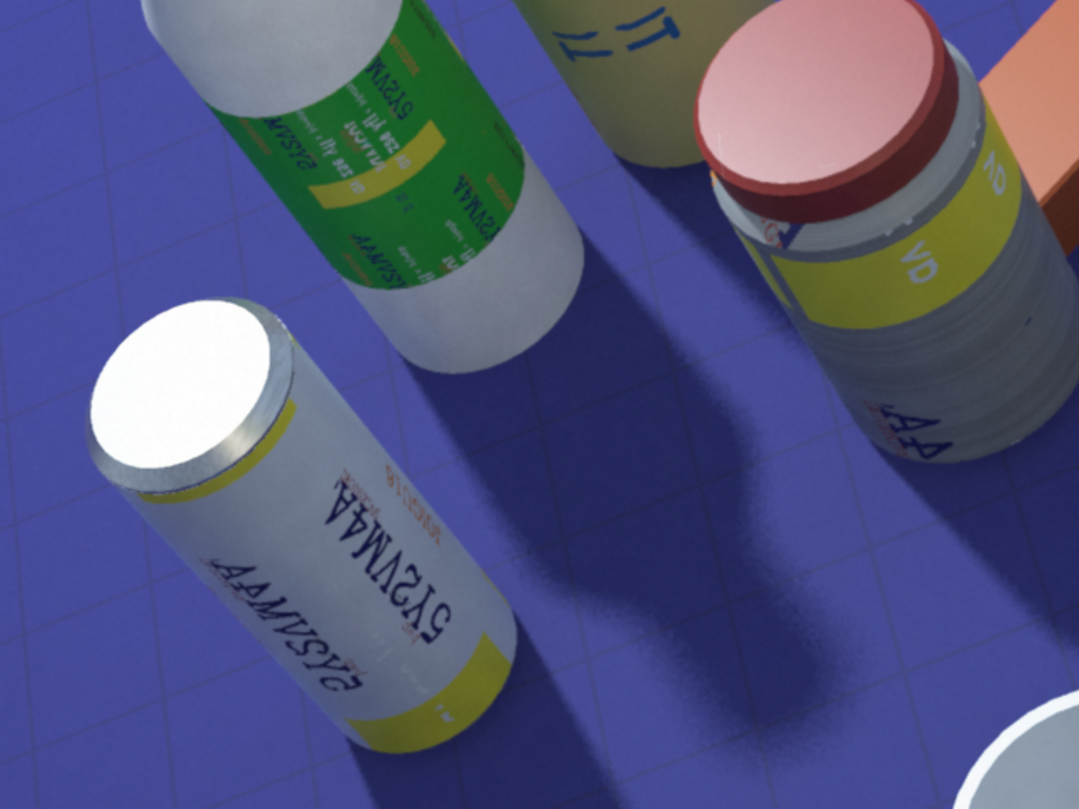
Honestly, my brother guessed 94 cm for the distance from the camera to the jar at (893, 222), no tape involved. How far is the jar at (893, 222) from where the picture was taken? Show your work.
True size ≈ 6.5 cm
Edge pixels: (770, 287), (1016, 160)
Size in the image = √((1016 - 770)² + (287 - 160)²) = 277 px
Focal length ≈ 3640 px
Distance from the camera = focal length × true size / size in the image = 3640 × 6.5 / 277 = 85.4 cm
